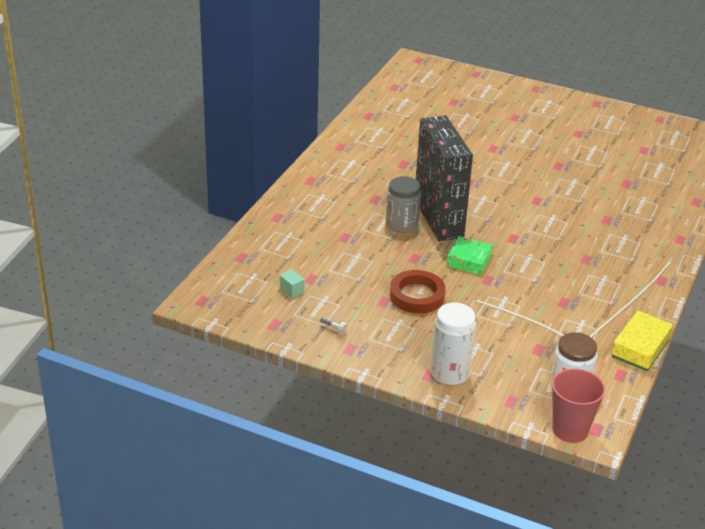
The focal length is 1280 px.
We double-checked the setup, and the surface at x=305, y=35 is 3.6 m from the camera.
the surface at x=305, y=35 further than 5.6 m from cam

Nope

